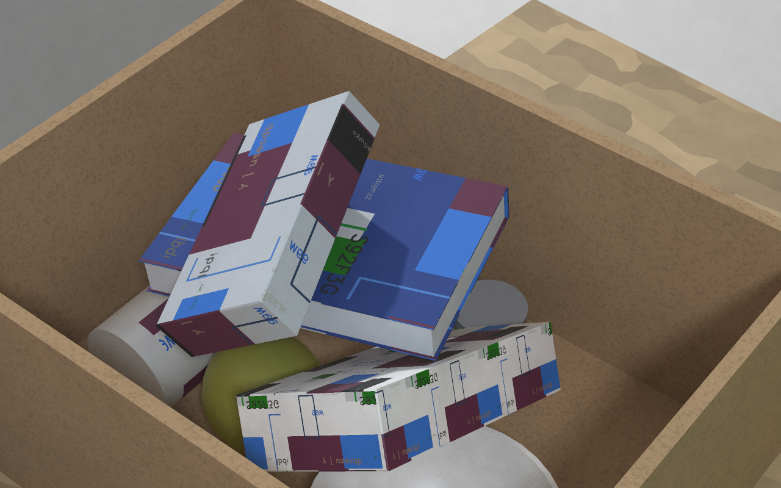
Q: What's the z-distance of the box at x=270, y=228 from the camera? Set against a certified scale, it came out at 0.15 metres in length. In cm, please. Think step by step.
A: Real size = 15.0 cm (your figure)
Opposite edges: (216, 351), (334, 96)
Apparent size = √((334 − 216)² + (351 − 96)²) = 281 px
Focal length ≈ 1490 px
Depth = focal length × real size / apparent size = 1490 × 15.0 / 281 = 79.5 cm
